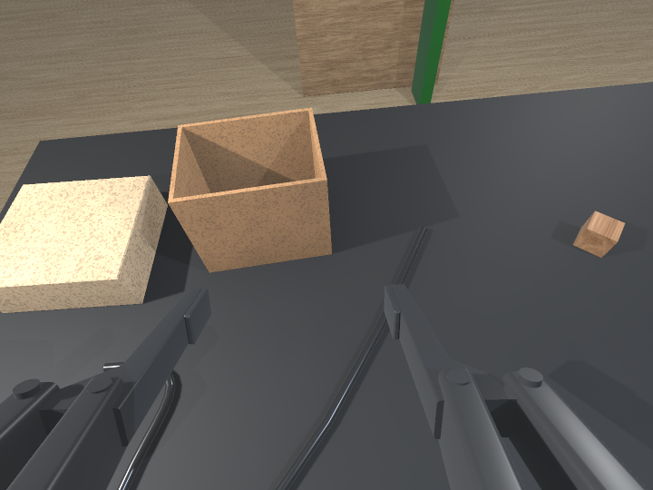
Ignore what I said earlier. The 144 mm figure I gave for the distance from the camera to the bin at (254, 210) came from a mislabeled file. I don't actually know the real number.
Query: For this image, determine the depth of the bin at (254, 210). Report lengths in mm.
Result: 246 mm
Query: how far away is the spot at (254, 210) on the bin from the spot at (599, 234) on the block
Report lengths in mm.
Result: 251 mm
